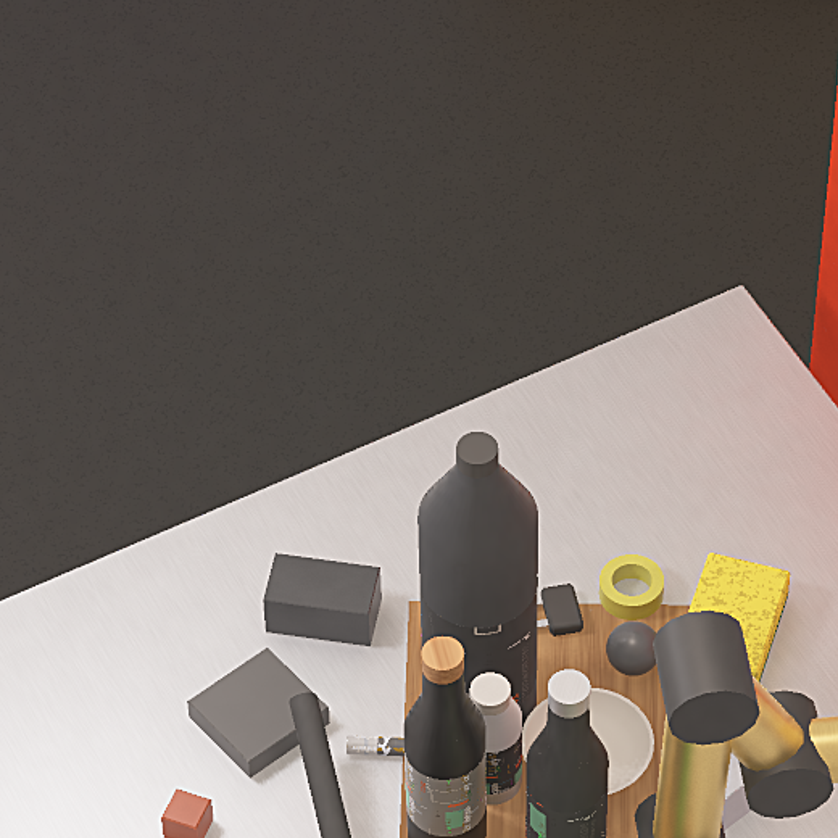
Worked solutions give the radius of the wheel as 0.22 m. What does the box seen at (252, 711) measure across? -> 0.08 m.
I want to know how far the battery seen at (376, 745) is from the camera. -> 2.92 m.
